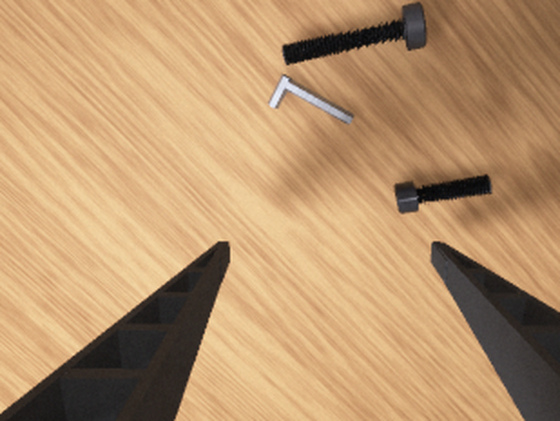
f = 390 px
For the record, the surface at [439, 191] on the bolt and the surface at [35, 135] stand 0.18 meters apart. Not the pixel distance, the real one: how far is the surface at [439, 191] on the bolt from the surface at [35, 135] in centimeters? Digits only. 18
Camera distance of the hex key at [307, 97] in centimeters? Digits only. 14.4
